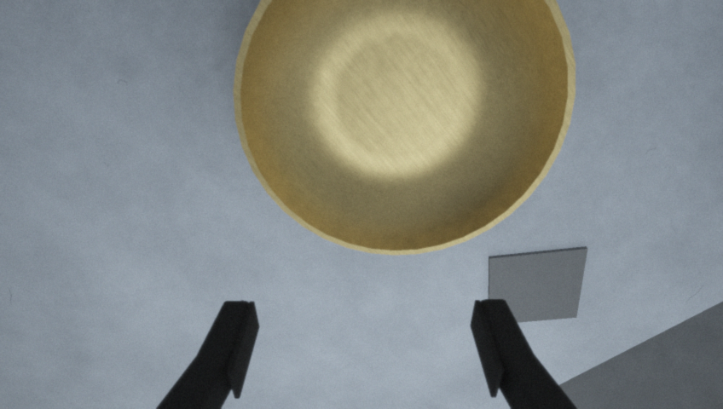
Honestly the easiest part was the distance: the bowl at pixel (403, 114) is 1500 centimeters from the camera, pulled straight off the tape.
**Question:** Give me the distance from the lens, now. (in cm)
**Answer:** I think there's been a mix-up: it looks like 20.3 centimeters, not 1500 centimeters.

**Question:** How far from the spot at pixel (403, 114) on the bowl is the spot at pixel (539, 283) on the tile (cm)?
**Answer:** Around 14.5 centimeters.

